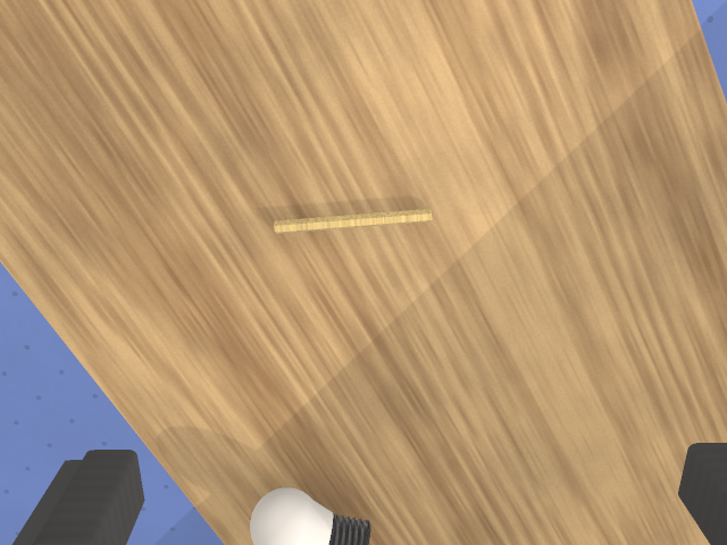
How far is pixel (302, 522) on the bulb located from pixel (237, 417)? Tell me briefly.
About 52 millimeters apart.
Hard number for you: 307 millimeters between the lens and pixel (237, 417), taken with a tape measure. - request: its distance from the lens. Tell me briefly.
307 millimeters from the camera.
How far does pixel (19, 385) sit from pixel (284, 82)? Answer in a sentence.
I get 183 millimeters.
